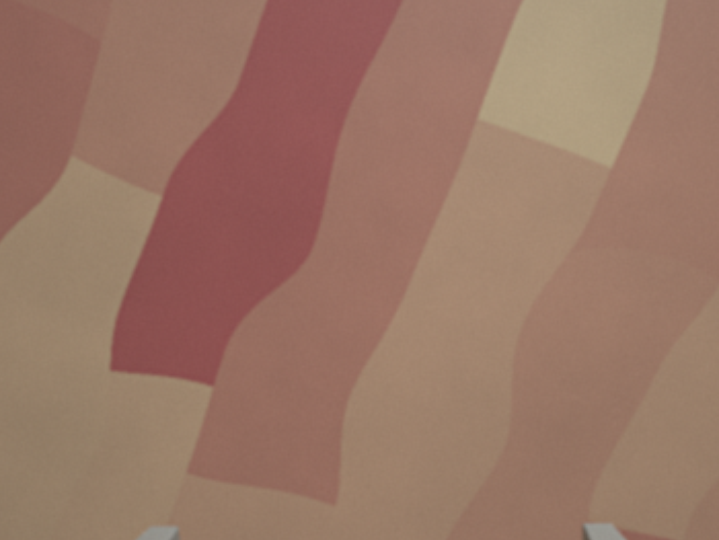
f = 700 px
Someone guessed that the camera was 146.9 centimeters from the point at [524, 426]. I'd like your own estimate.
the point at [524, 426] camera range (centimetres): 22.6
